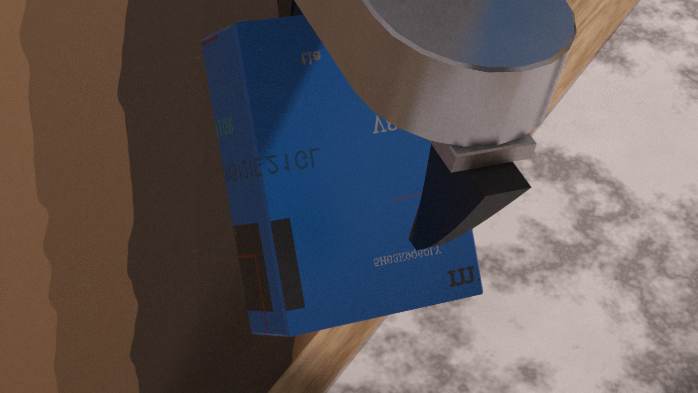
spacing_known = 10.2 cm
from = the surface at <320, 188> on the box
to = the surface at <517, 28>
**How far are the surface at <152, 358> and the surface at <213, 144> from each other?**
27.4 cm

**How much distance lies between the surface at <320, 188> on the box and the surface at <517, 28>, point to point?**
10.2 cm

